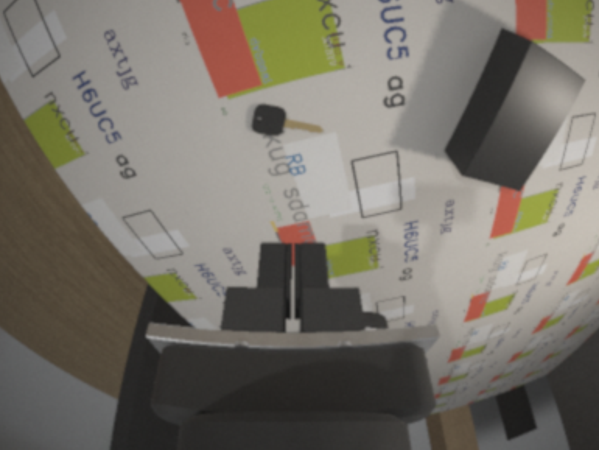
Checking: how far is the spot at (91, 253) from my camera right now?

60.1 inches or so.

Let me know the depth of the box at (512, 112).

Close to 6.7 inches.

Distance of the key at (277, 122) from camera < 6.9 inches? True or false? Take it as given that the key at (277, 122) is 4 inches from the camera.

true

